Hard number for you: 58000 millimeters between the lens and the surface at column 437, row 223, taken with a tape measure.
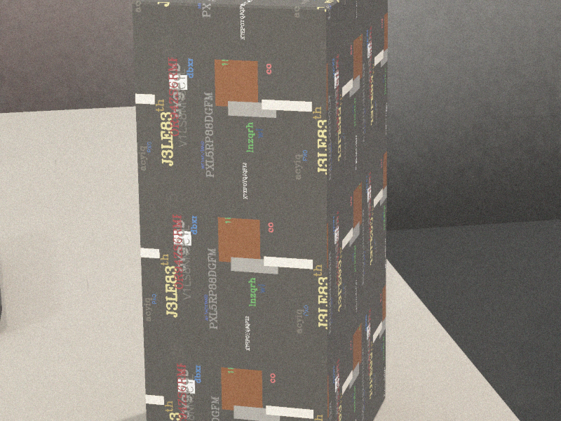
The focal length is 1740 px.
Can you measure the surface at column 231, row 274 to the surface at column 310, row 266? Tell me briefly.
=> About 28 millimeters, straight-line.
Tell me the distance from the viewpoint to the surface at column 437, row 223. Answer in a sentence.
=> 58000 millimeters can't be right. It looks like about 3697 millimeters.
